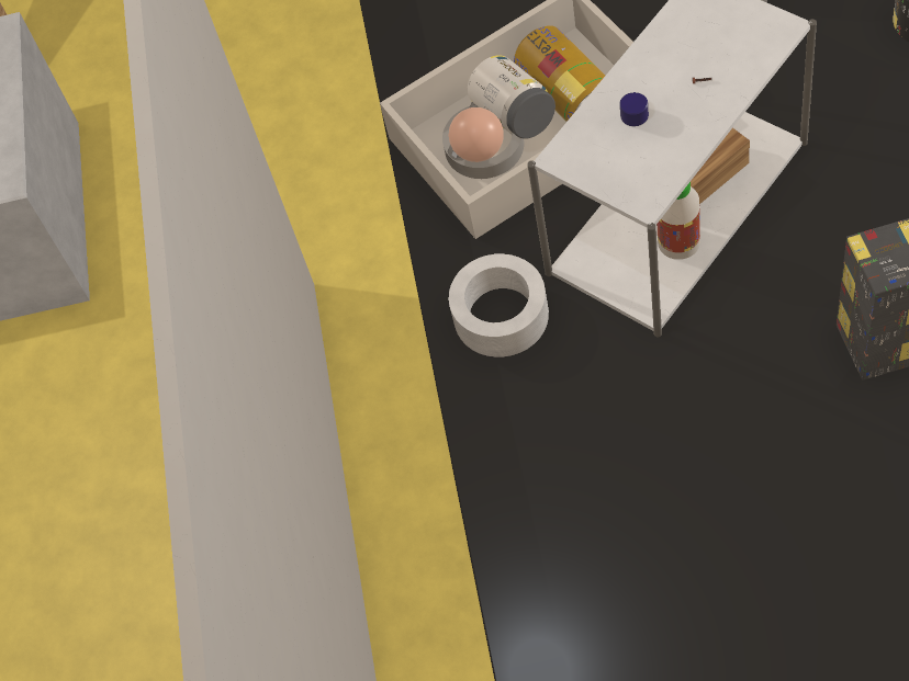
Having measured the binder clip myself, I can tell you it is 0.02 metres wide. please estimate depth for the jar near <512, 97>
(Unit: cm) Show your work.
Actual size ≈ 6.3 cm
Opposite edges: (496, 115), (529, 75)
Size in the image = √((529 - 496)² + (115 - 75)²) = 52 px
Focal length ≈ 1650 px
Depth = focal length × actual size / size in the image = 1650 × 6.3 / 52 = 199.9 cm
